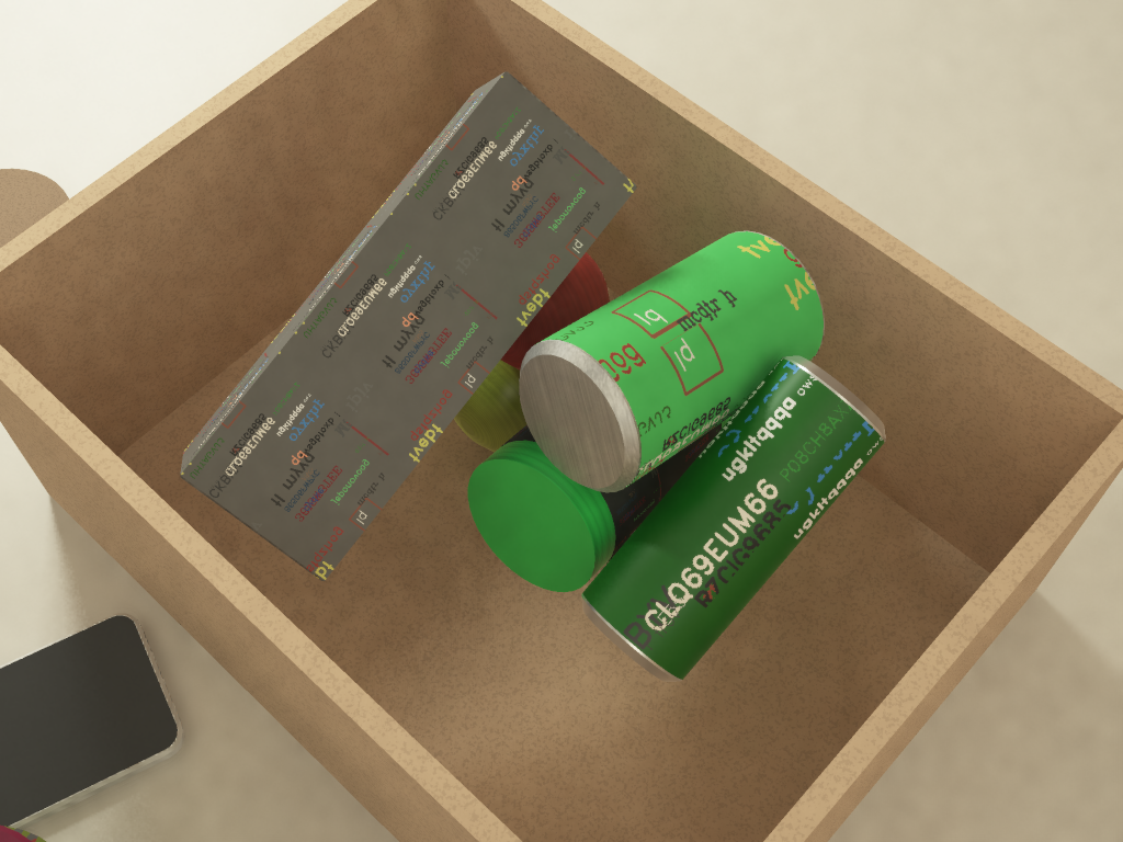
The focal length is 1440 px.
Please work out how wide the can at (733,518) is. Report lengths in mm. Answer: Just about 52 mm.
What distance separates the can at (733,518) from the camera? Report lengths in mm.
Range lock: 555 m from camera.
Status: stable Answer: 555 m can't be right. It looks like about 555 mm.
